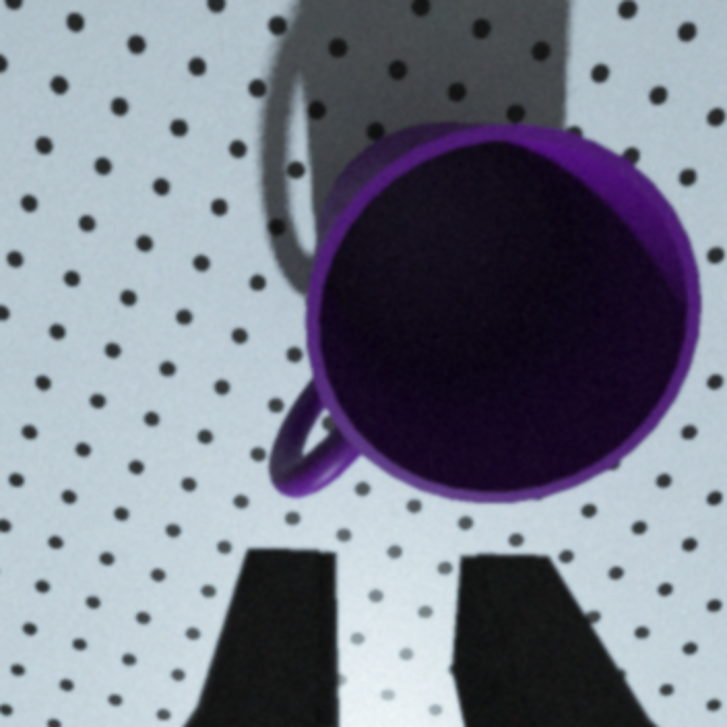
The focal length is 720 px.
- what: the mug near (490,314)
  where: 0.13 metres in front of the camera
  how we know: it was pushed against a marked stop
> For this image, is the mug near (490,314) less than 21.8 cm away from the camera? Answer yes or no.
yes
